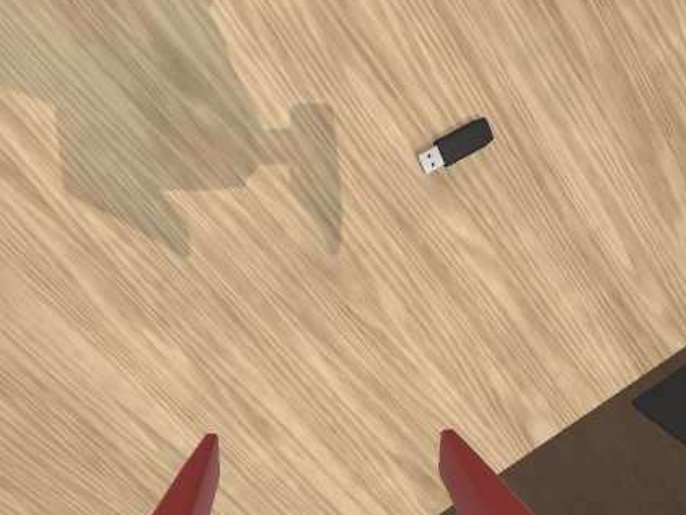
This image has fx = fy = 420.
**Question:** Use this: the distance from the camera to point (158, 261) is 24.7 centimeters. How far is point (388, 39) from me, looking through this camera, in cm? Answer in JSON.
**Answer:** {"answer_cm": 23.6}

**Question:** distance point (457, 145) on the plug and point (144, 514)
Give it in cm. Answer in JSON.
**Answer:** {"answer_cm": 32.2}

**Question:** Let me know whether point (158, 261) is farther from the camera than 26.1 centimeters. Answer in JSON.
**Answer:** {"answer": false}

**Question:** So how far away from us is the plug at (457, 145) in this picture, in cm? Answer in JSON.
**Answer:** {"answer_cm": 24.5}

